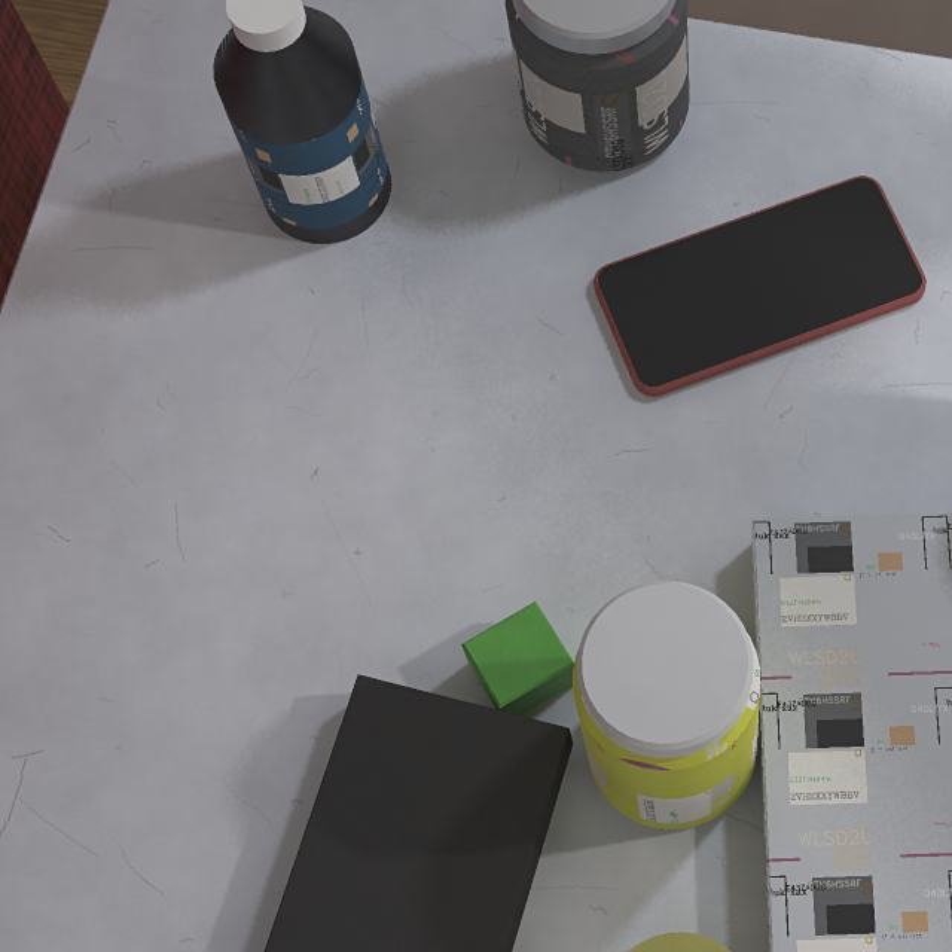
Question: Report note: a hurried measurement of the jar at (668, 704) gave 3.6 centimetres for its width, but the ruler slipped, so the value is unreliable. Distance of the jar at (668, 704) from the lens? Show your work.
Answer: Real span: about 6.8 cm
Edge pixels: (576, 705), (757, 705)
Apparent span = 757 - 576 = 181 px
Focal length: about 2090 px
Depth = focal length * real span / apparent span = 2090 * 6.8 / 181 = 78.5 cm
